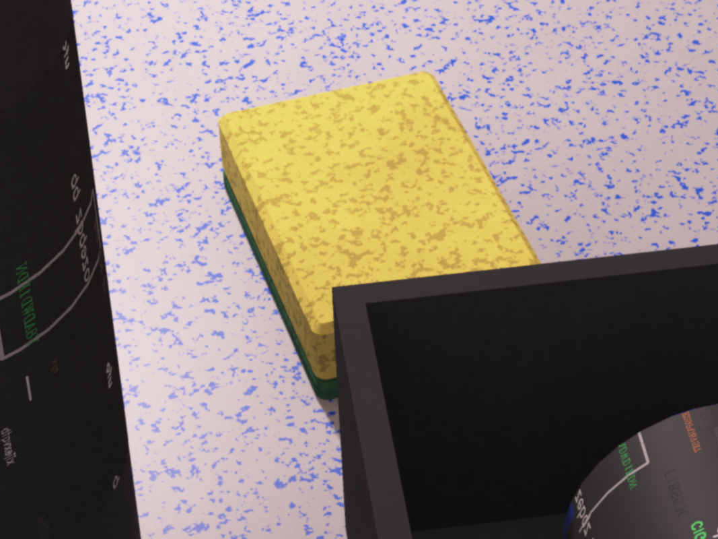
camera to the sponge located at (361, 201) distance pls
665 mm
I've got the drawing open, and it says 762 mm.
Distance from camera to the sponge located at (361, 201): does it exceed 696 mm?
yep
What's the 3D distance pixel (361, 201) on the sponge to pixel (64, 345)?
178 mm
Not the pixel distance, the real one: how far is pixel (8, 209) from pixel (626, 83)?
331 mm
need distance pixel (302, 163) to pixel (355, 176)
18 mm
